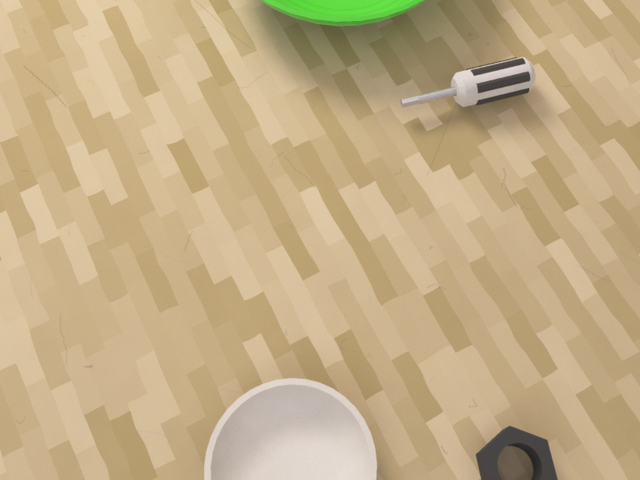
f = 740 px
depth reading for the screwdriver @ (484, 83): 41 cm
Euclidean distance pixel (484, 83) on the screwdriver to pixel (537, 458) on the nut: 20 cm
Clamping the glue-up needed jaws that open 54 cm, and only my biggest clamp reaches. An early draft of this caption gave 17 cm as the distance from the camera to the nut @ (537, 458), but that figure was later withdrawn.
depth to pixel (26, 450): 37 cm
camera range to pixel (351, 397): 38 cm
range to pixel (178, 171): 42 cm
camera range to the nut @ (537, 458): 35 cm
